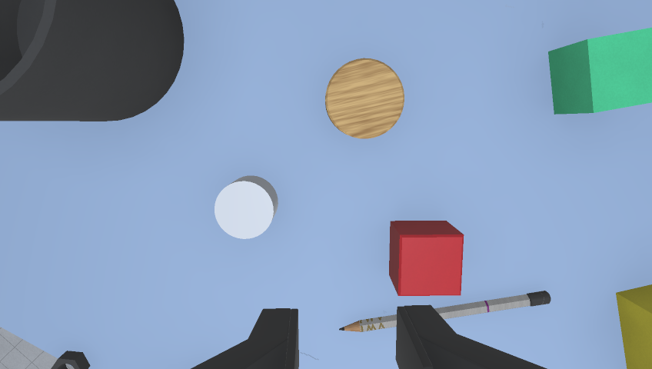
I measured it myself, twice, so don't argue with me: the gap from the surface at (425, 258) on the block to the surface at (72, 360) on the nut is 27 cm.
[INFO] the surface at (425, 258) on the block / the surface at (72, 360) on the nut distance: 27 cm.
